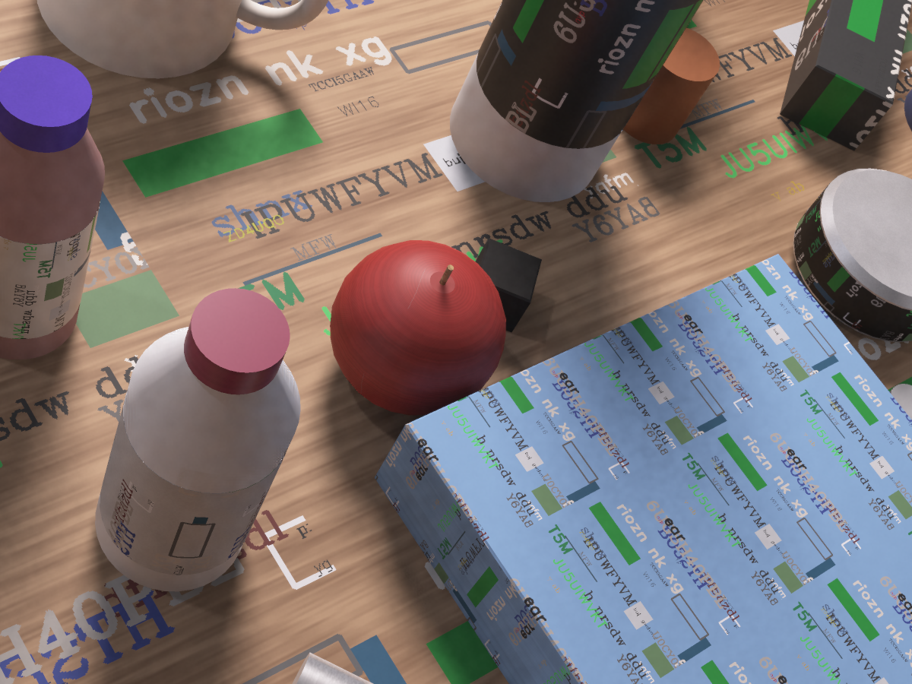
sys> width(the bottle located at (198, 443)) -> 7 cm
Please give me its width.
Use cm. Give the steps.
Physical span = 7.0 cm (as stated)
No estimate is needed, so the answer is 7.0 cm.
